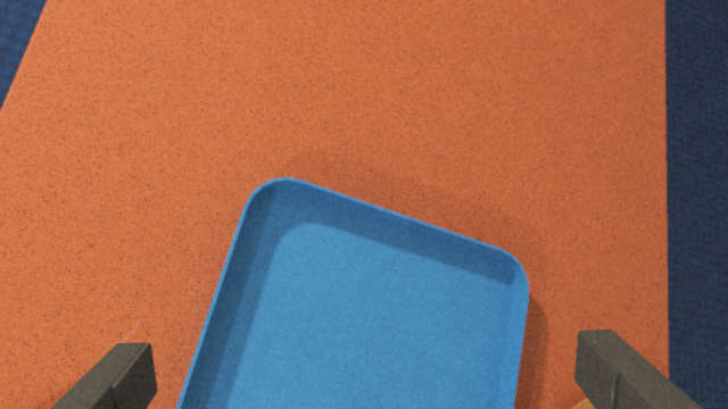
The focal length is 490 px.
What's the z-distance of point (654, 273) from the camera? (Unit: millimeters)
415
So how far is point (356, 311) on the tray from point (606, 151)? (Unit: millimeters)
268
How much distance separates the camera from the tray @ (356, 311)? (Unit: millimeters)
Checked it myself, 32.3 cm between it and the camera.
323
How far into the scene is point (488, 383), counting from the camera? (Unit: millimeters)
341
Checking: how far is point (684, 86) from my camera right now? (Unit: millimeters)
1671
